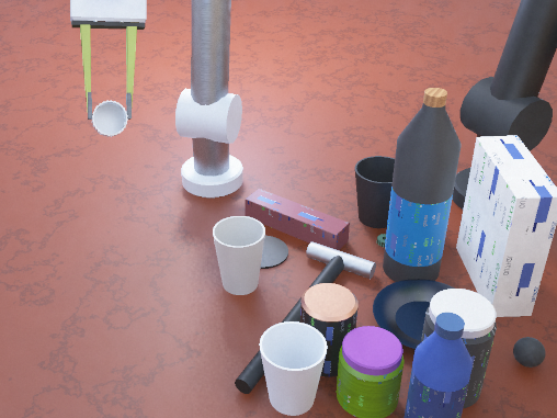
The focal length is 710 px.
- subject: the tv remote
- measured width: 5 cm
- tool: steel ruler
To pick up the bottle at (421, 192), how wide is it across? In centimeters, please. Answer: The physical width of the bottle at (421, 192) comes out to 8.4 cm.
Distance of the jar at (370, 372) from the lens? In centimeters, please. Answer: In camera coordinates, the jar at (370, 372) has a depth of 84.9 cm.
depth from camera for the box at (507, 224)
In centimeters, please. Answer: Relative to the camera, the box at (507, 224) sits at a depth of 95.9 cm.
